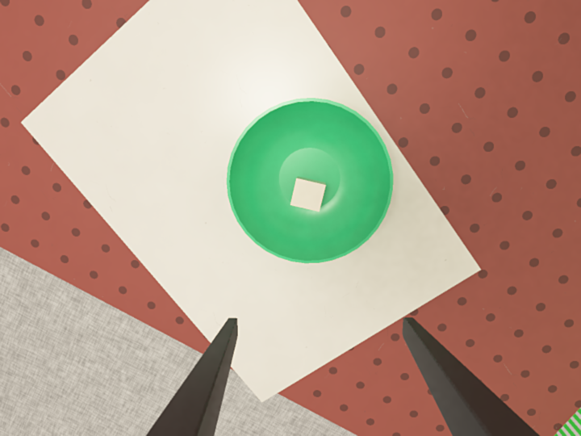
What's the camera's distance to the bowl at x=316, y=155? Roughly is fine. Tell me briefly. Roughly 0.4 m.
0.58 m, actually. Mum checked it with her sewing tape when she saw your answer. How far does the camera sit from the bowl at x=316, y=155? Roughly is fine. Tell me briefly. It's 0.58 m away.
